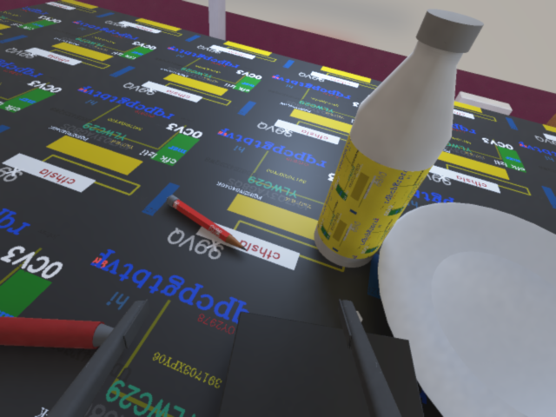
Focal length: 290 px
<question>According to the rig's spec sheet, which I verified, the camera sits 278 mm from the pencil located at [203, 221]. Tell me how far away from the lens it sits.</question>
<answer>I'll go with the given 278 mm.</answer>
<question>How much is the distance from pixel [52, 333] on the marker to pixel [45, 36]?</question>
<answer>I get 633 mm.</answer>
